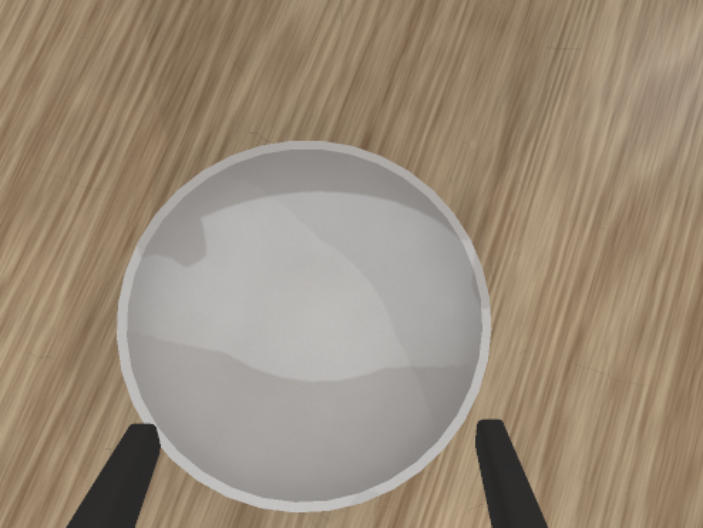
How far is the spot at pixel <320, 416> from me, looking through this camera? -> approx. 21 centimetres
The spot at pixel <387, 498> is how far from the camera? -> approx. 21 centimetres
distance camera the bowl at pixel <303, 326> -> approx. 21 centimetres
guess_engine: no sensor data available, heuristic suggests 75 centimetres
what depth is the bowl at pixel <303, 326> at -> approx. 21 centimetres
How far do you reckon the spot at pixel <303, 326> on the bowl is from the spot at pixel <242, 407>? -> approx. 4 centimetres
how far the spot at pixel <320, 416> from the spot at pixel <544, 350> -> approx. 9 centimetres
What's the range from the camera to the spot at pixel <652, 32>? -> approx. 25 centimetres
